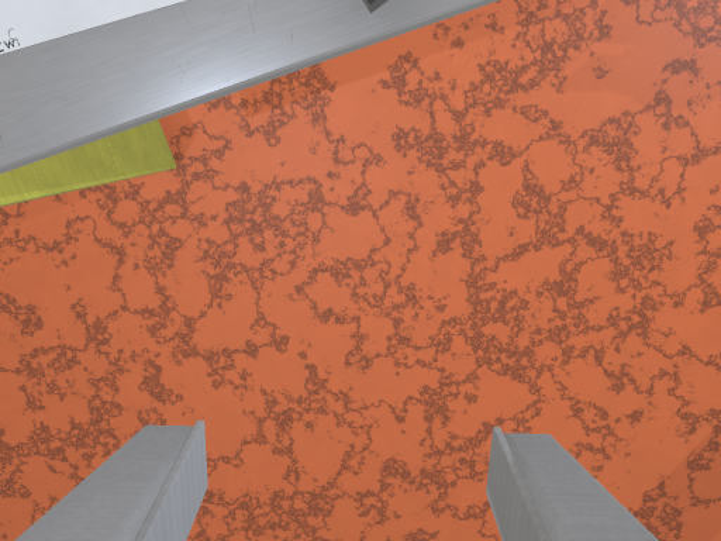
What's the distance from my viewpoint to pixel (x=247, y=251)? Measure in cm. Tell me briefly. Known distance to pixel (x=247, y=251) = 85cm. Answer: It's 85cm away.
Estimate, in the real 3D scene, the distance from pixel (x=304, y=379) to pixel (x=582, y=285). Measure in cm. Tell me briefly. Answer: It comes to 46.1cm.
